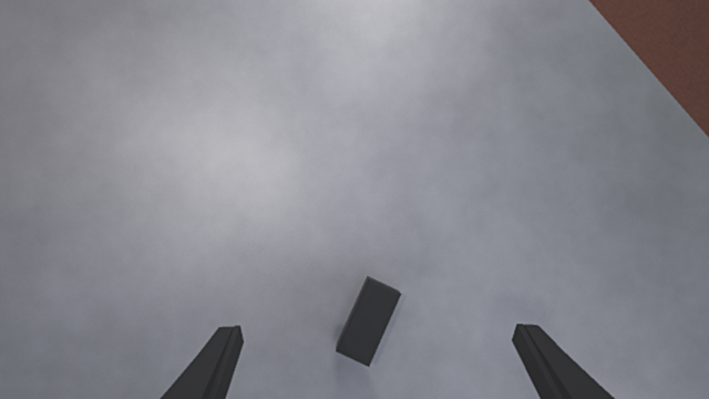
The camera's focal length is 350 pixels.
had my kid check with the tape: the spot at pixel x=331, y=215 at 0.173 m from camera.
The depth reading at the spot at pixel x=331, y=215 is 0.173 m.
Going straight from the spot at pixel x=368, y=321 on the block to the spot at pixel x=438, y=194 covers 0.071 m.
